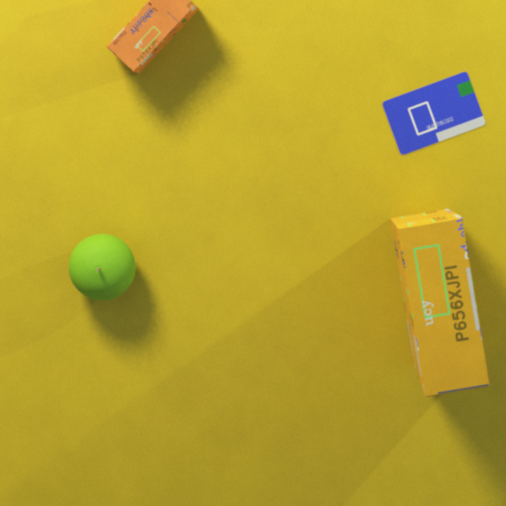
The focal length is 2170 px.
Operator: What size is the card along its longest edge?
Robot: 0.09 m
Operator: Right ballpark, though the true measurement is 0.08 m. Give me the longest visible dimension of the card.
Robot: 0.08 m
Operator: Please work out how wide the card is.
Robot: 0.05 m
